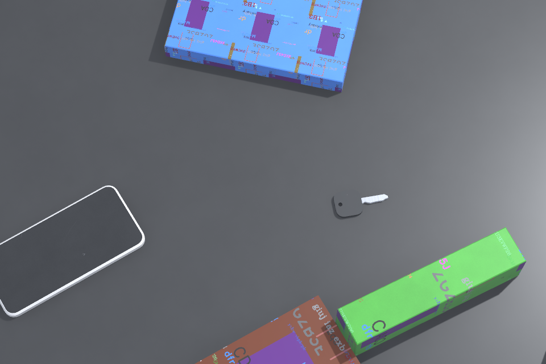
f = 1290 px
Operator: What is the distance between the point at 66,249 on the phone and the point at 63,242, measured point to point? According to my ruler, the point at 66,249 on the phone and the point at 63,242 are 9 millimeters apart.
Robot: 9 millimeters.
